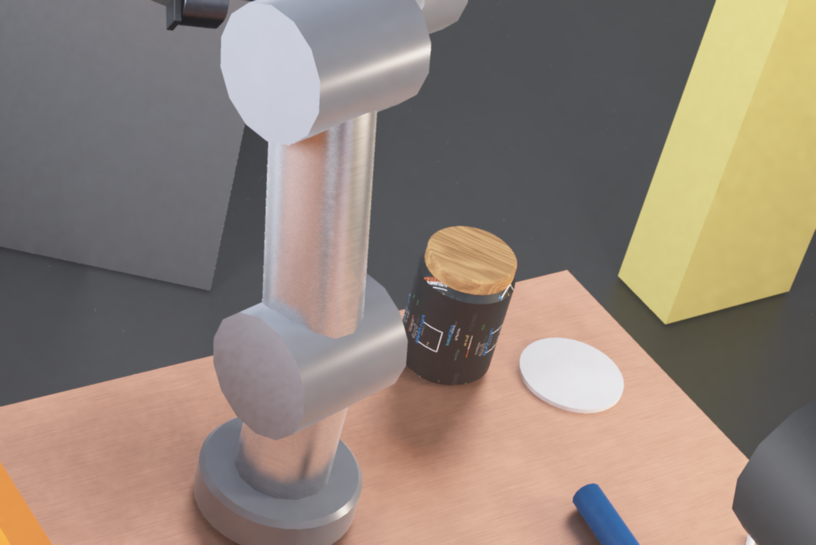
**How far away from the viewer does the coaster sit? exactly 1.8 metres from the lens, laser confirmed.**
1.8 metres.

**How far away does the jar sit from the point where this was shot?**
1.7 metres.

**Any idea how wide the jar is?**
0.08 metres.

